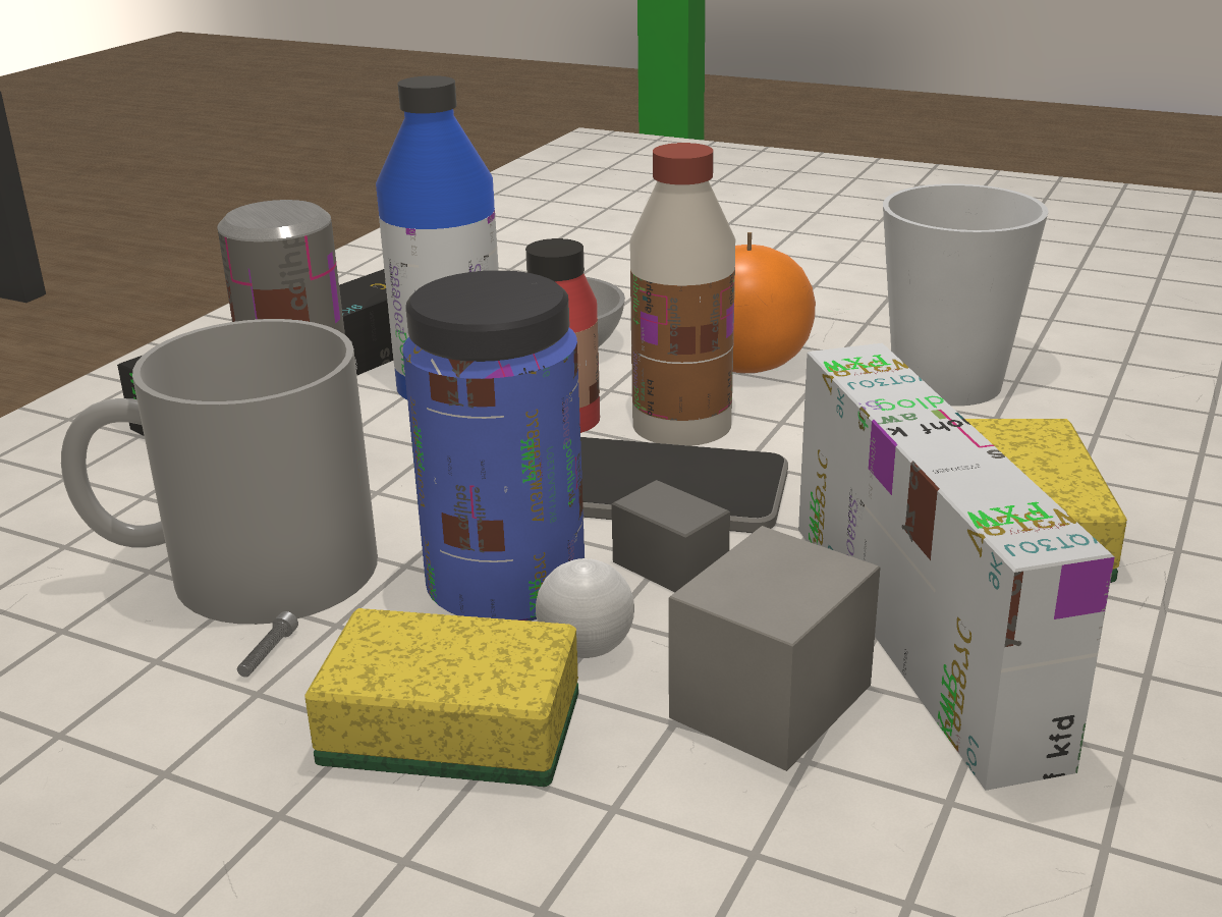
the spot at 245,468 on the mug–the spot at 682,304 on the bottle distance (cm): 24
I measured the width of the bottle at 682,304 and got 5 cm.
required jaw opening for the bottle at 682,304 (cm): 5
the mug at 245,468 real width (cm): 12
